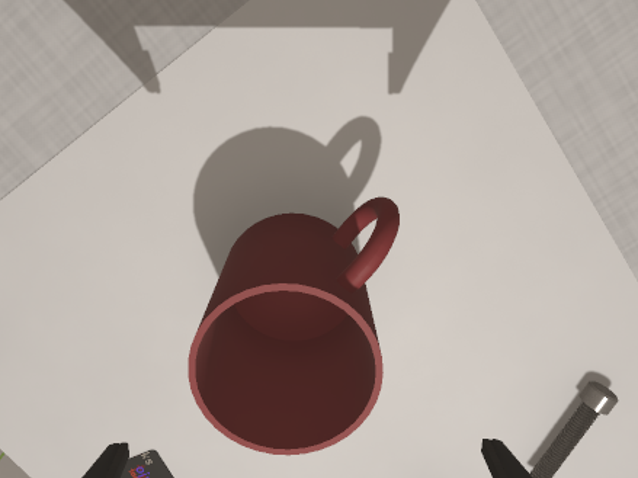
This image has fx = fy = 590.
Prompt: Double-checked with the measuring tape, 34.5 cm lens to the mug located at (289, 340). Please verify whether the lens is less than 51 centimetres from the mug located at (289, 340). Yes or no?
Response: yes

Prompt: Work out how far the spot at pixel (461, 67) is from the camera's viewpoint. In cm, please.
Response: It's 30.4 centimetres away.

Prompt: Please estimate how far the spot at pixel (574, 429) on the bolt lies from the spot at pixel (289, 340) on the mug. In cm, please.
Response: Straight line: 18 centimetres.

